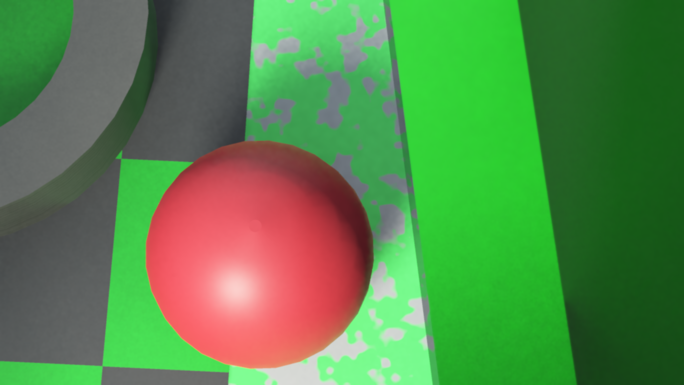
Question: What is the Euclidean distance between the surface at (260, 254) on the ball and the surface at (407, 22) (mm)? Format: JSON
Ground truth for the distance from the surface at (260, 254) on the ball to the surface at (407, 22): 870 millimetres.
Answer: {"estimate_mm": 870}

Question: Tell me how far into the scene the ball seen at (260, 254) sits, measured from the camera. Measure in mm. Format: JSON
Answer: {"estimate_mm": 342}

